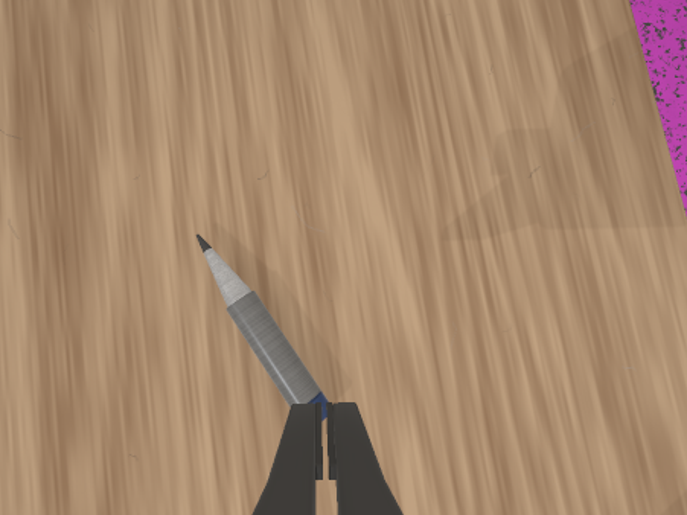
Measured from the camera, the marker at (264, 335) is 7.1in away.
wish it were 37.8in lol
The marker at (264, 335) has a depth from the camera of 7.1in.
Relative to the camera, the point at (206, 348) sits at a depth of 7.6in.
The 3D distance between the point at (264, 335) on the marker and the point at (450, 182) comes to 4.2in.
